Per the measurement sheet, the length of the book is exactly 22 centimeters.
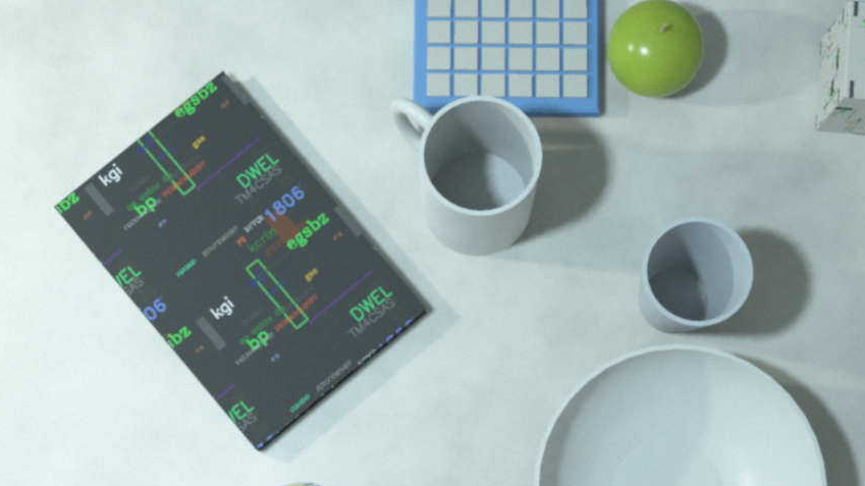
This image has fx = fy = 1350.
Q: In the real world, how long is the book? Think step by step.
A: Actual span ~ 22.0 cm (your figure)
Answer: 22.0 cm
